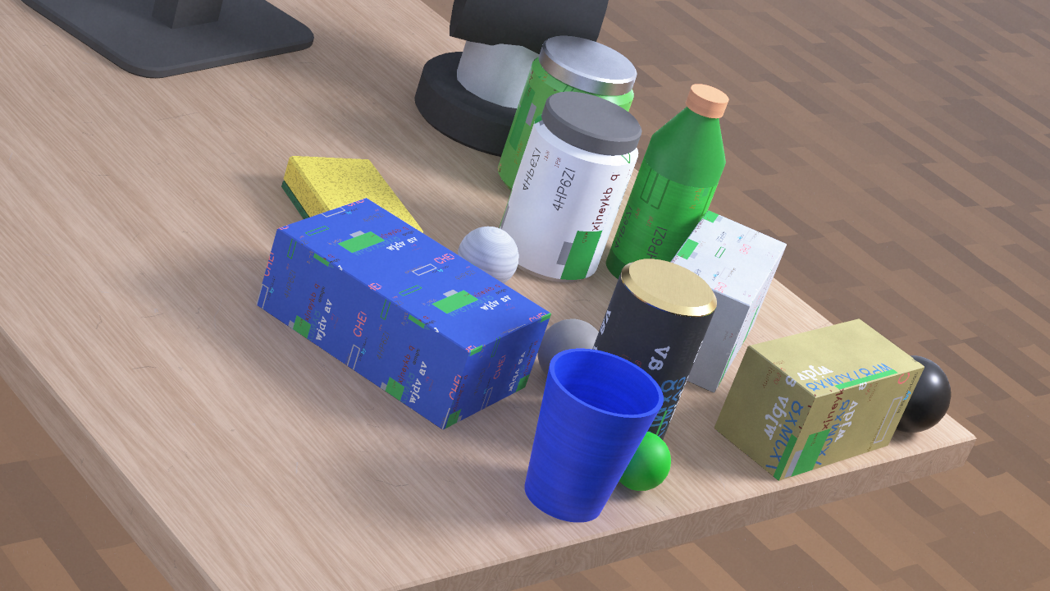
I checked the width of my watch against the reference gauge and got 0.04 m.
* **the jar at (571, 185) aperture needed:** 0.08 m
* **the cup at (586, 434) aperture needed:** 0.06 m
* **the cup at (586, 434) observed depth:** 1.24 m
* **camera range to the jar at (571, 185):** 1.5 m
